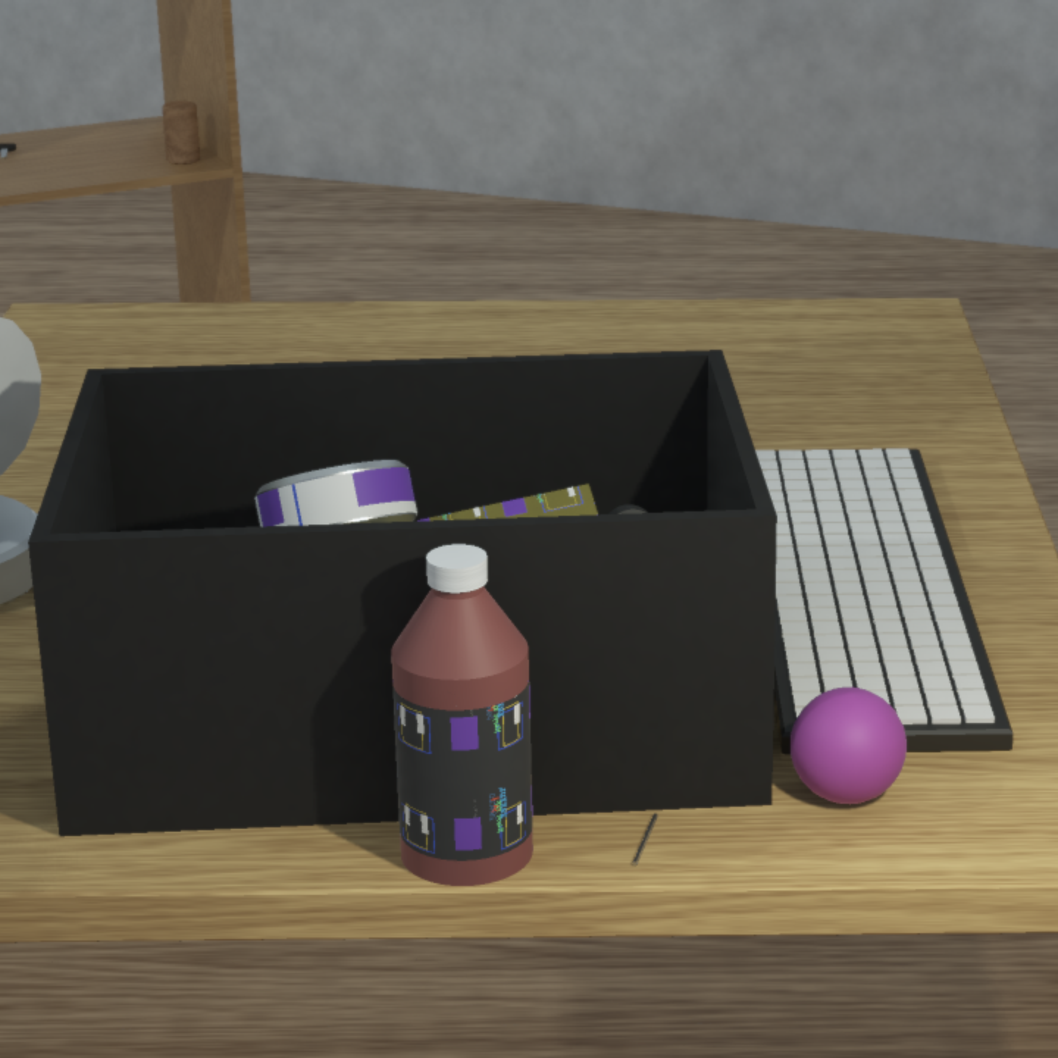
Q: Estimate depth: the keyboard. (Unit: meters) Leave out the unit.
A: 1.61
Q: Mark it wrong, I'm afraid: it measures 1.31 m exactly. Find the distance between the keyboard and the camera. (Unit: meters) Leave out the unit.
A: 1.31
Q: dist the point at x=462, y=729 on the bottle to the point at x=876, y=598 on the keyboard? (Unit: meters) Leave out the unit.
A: 0.32
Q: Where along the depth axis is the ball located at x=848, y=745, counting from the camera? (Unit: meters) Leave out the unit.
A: 1.11
